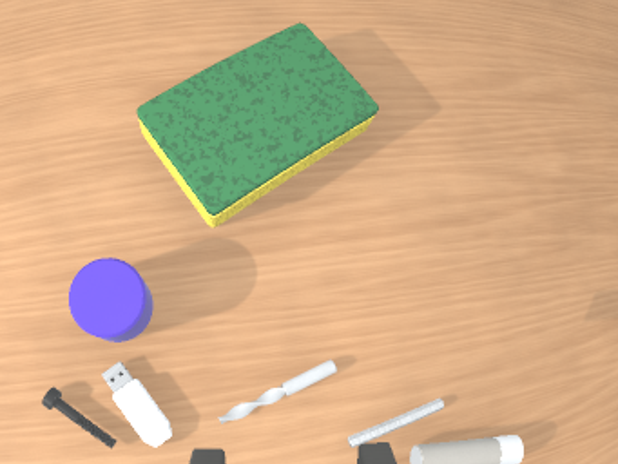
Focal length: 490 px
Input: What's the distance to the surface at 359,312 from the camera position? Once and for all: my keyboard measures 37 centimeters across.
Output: Roughly 26.6 centimeters from the viewpoint.
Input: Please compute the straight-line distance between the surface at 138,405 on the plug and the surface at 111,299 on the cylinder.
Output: Close to 5.5 centimeters.
